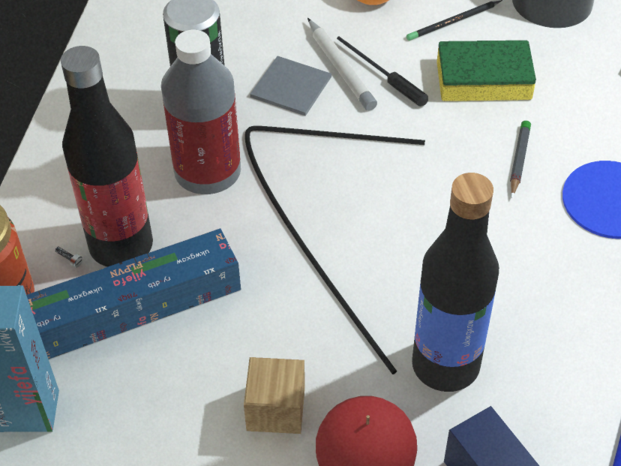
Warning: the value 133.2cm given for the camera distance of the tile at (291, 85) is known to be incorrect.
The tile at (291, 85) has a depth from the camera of 122.6cm.
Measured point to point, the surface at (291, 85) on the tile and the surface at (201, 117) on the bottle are 19.1cm apart.
